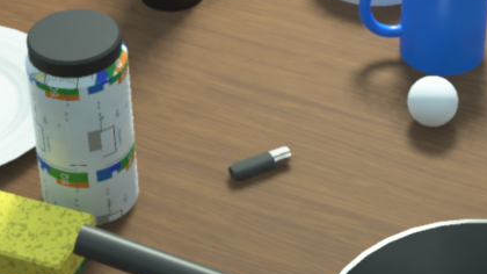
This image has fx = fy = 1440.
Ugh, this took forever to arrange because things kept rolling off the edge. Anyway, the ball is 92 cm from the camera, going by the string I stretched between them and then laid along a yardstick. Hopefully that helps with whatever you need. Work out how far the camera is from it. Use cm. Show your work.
Depth ≈ 92.0 cm (from the question)
There's nothing to calculate: the depth is 92.0 cm.
